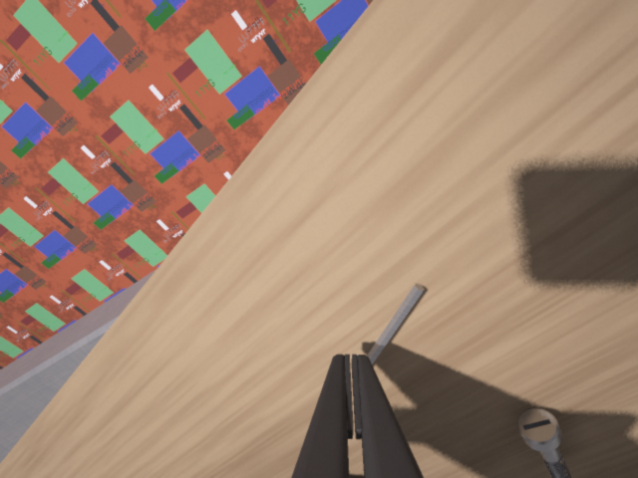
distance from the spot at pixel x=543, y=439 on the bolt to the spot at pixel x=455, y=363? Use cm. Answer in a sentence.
I'd say 4.6 cm.
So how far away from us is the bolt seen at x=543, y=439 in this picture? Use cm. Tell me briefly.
14.8 cm or so.
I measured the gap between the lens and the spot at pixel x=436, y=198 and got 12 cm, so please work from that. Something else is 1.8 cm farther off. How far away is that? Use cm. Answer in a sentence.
That would be 13.8 cm.
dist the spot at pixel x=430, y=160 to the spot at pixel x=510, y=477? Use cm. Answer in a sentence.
It comes to 19.4 cm.
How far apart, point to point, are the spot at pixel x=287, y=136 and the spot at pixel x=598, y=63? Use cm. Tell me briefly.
Straight line: 8.4 cm.
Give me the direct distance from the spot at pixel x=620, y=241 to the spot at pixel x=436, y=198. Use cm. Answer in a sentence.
I get 6.5 cm.
